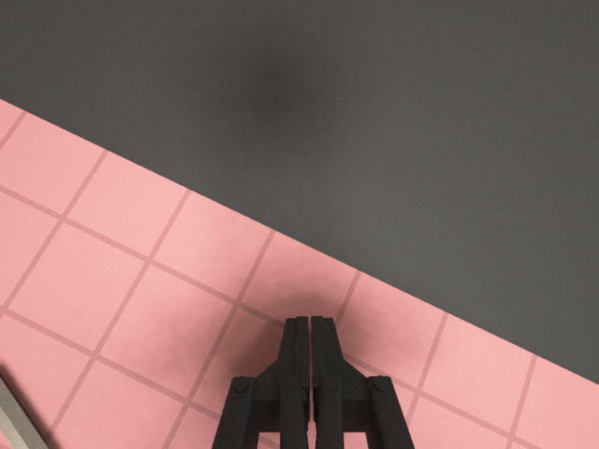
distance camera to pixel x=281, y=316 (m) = 0.125
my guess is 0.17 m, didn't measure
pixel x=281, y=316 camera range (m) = 0.125
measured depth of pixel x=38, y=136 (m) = 0.134
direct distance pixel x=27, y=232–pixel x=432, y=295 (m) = 0.188
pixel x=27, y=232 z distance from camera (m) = 0.126
